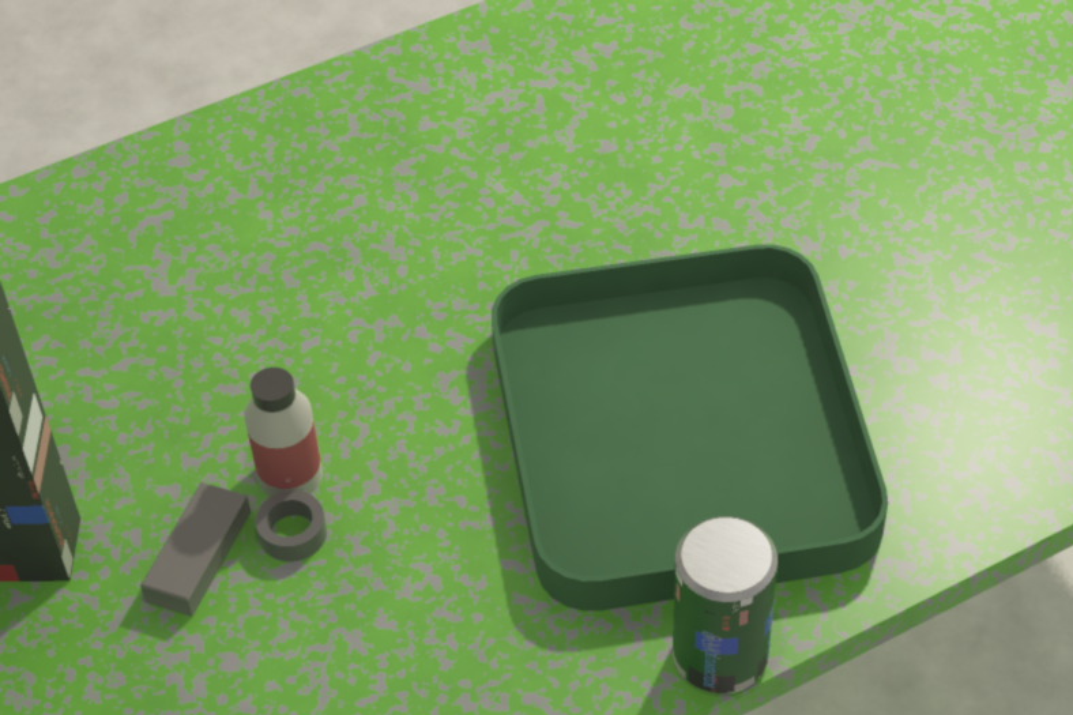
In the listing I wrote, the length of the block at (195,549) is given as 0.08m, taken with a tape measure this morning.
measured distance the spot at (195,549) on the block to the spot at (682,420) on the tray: 0.3m
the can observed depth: 1.16m
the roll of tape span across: 0.04m
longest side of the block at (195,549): 0.08m
